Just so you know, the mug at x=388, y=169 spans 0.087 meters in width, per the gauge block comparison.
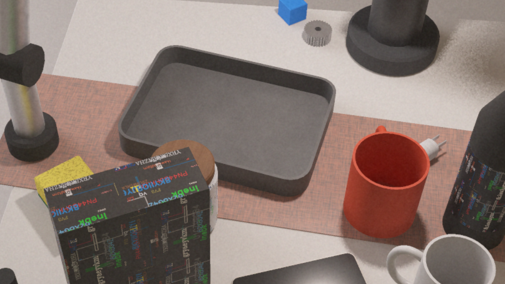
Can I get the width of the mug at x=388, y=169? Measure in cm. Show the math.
True span ≈ 8.7 cm (your figure)
No estimate is needed, so the answer is 8.7 cm.
